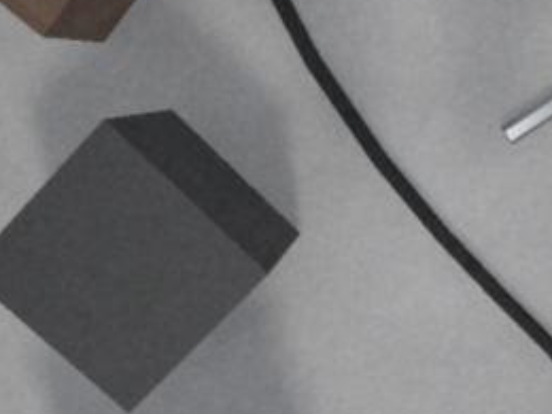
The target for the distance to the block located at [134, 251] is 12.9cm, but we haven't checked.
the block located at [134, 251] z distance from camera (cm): 16.6
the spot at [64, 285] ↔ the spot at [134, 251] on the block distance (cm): 1.6
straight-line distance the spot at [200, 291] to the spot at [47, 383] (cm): 7.5
